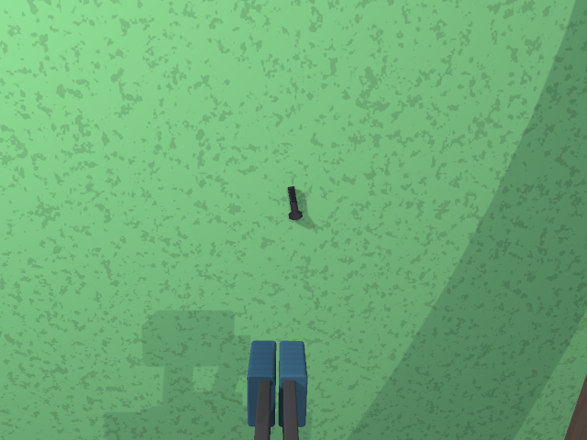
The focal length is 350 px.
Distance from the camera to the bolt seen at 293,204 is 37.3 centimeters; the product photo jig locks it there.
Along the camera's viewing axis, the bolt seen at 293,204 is 37.3 centimeters out.
